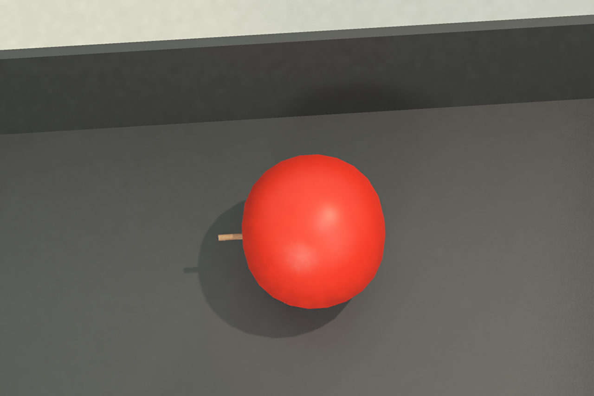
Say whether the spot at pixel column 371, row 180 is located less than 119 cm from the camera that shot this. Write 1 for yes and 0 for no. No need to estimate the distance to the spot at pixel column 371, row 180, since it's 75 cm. 1.
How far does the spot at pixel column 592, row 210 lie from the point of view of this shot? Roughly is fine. 75 cm.
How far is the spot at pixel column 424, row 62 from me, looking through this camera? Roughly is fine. 73 cm.
